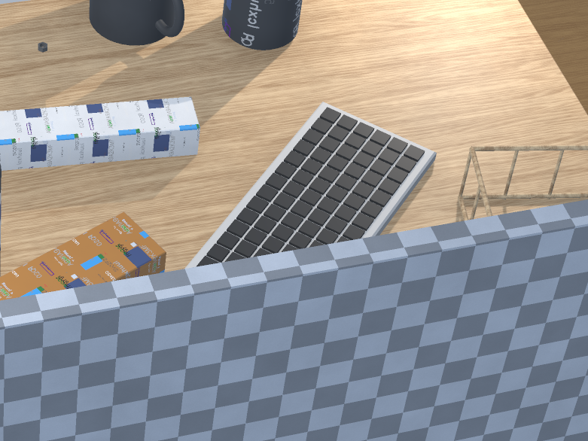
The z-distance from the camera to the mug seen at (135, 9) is 2.06 m.
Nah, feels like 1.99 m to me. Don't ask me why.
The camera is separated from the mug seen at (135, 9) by 2.06 m.
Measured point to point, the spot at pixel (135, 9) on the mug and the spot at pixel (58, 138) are 0.2 m apart.
